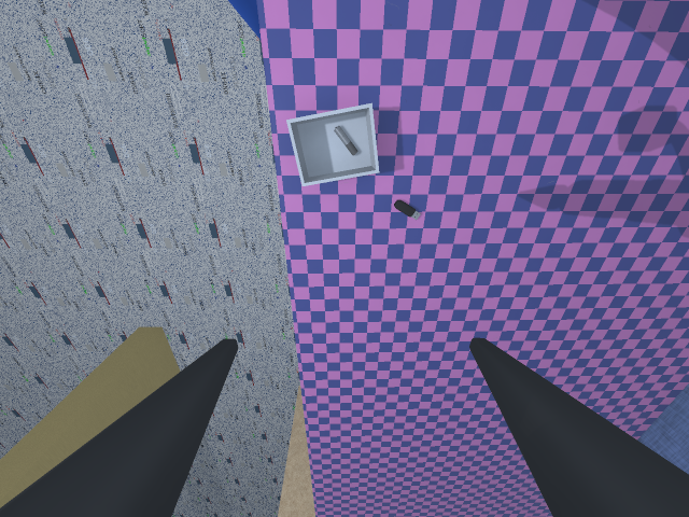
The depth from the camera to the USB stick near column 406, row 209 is 16 inches.
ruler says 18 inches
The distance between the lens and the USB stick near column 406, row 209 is 18 inches.
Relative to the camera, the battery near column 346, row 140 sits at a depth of 15.8 inches.
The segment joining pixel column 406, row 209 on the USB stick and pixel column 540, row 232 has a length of 11.1 inches.
